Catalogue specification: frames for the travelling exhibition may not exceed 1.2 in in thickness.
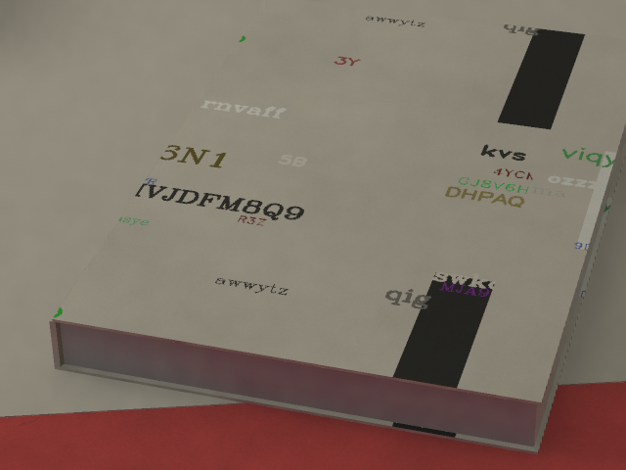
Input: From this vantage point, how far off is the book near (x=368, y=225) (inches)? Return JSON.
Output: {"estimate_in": 24.2}
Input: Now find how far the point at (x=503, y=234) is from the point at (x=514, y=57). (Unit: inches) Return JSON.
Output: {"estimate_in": 4.6}
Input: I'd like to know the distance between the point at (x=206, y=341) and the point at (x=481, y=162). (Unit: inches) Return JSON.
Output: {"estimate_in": 5.2}
